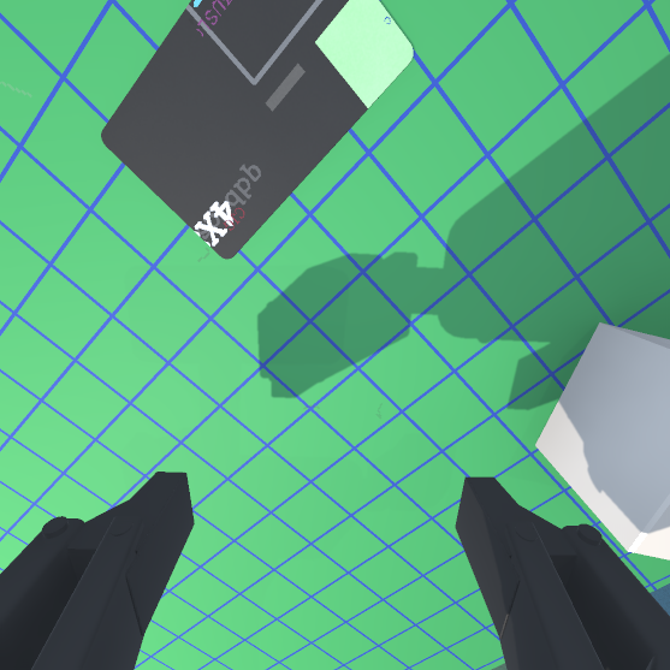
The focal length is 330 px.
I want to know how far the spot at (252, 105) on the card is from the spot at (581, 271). 12.2 centimeters
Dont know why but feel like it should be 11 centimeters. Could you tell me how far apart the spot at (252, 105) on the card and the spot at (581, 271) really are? 12.2 centimeters
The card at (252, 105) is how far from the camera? 10 centimeters
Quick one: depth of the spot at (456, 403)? 13.2 centimeters
